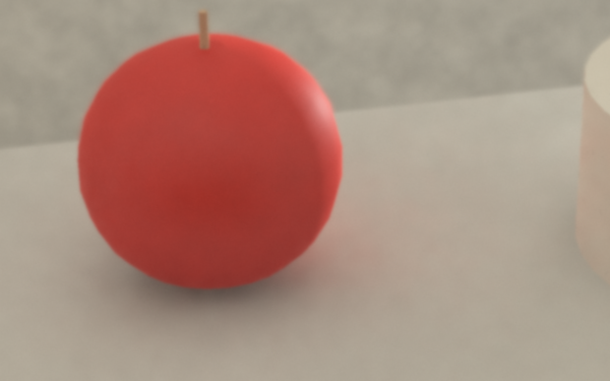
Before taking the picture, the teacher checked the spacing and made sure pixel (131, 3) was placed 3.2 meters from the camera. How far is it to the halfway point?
1.6 meters
